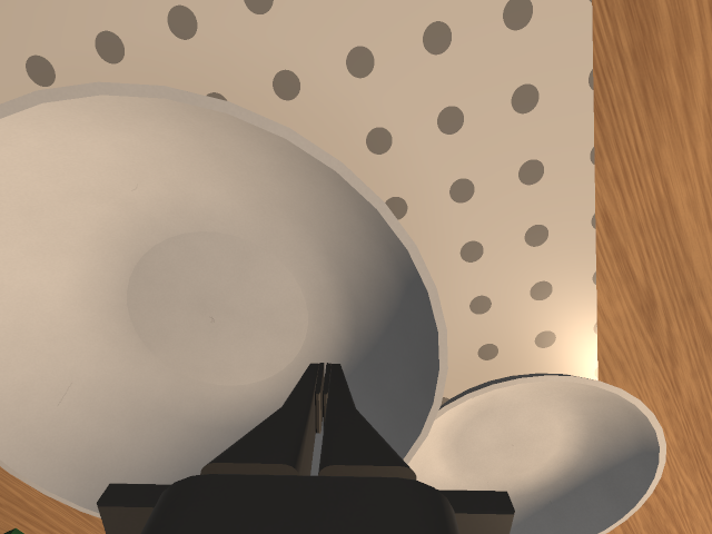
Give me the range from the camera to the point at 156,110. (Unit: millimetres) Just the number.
105
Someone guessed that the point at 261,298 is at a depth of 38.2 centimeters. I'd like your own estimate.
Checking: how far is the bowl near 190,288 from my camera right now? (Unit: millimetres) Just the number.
166
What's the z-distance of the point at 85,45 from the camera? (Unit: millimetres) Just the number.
131
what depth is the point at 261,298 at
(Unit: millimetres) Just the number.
168
